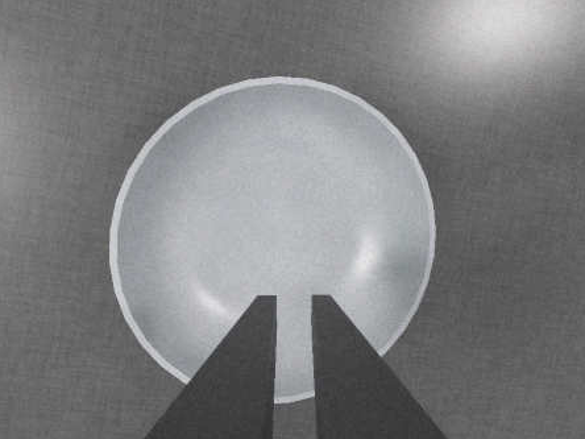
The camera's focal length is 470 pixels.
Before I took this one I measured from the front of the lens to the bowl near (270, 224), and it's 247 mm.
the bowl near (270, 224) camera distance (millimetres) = 247
